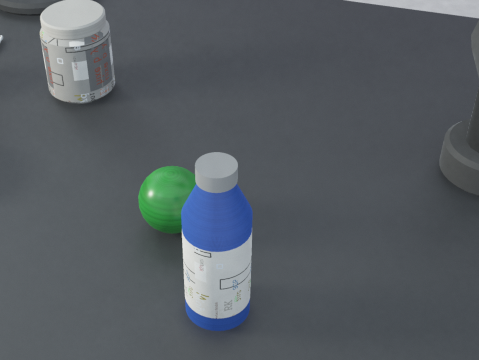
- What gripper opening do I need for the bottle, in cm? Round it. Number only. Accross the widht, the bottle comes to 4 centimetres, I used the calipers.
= 4
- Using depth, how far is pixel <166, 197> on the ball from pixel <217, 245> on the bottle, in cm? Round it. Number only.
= 10
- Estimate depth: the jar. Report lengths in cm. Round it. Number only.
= 66
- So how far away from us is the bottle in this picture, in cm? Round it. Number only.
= 44
